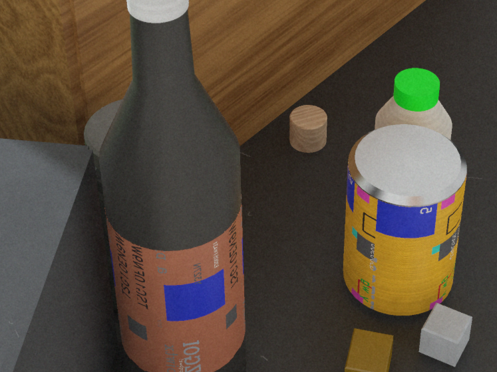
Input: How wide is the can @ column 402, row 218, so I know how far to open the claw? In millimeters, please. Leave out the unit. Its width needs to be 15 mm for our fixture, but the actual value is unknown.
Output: 72
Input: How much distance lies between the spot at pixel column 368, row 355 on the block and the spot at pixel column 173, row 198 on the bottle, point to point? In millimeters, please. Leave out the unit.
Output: 202
